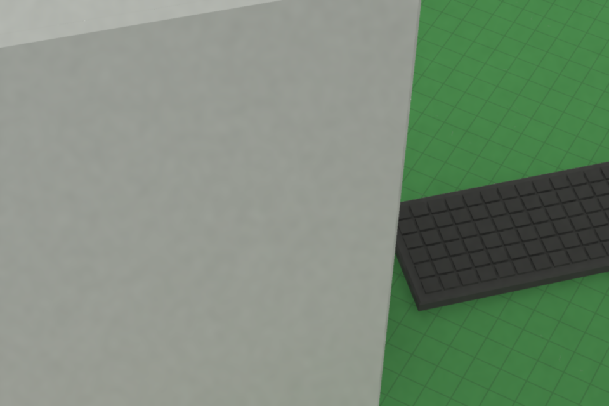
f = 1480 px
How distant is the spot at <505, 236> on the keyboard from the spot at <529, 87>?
About 23.5 cm.
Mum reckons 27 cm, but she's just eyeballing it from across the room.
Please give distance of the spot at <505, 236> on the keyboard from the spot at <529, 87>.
About 23.5 cm.
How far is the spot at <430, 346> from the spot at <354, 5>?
About 65.5 cm.
